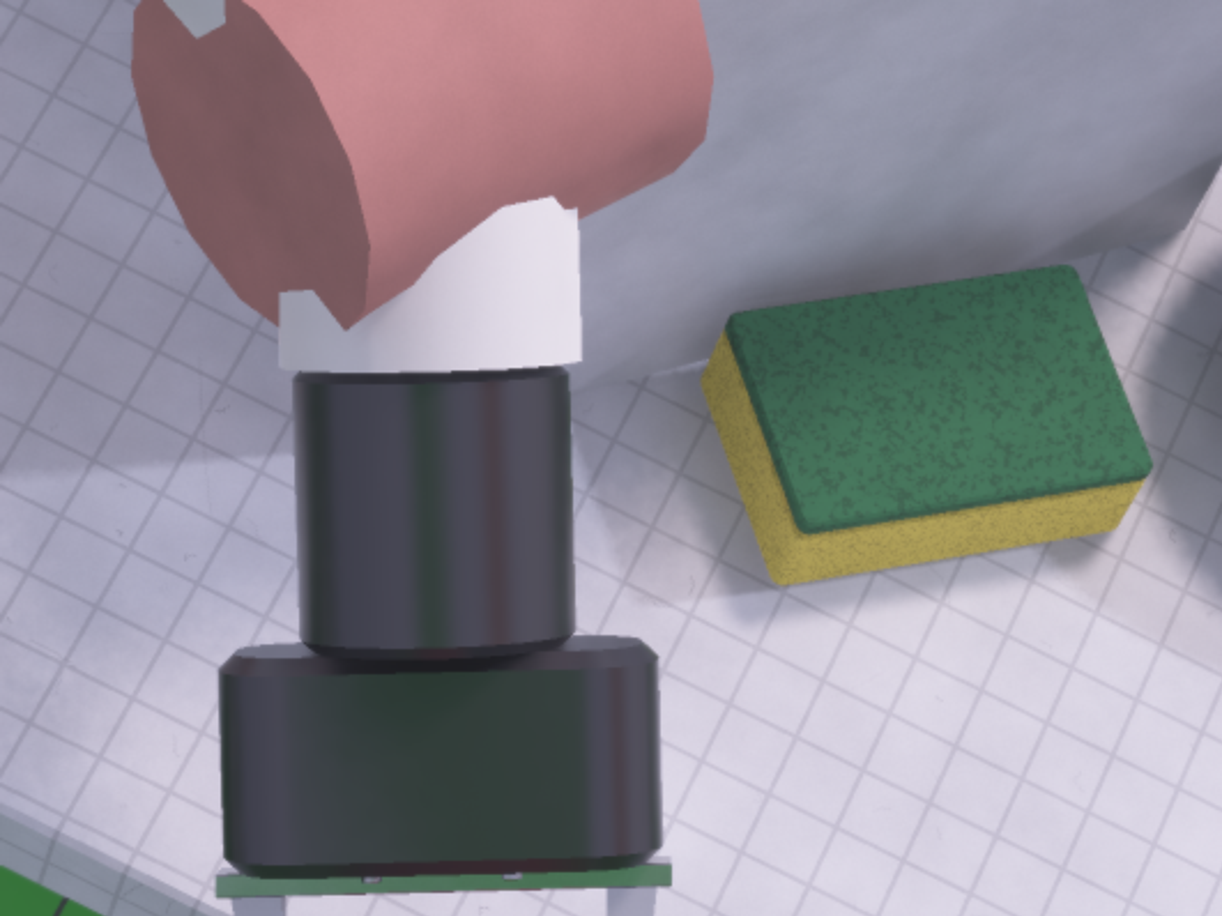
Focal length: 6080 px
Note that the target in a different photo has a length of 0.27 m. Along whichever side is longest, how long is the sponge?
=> The span of the sponge along its longest direction is 0.12 m.
